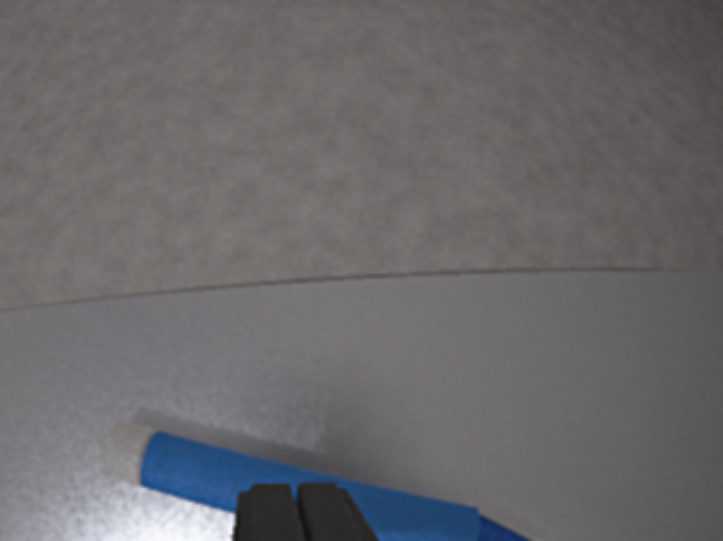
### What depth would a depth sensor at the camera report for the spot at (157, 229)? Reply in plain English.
1.04 m.

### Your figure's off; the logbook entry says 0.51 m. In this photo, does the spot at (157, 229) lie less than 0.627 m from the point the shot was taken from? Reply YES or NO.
YES

